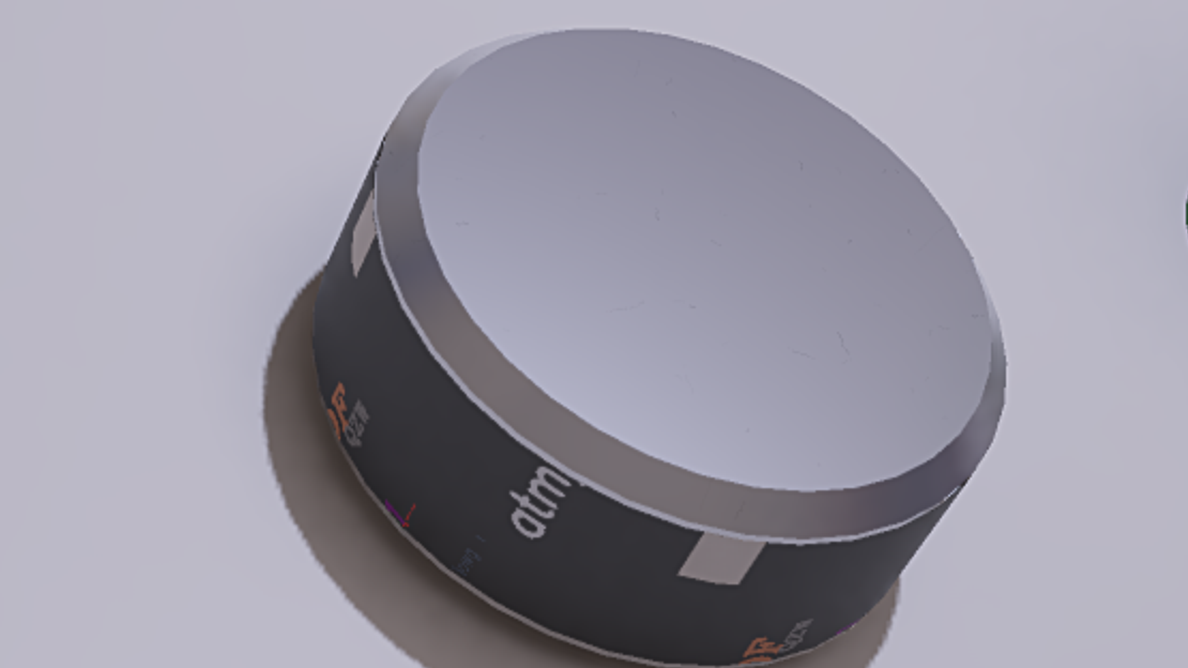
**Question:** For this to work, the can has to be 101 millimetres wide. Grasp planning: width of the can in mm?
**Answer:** About 81 millimetres.

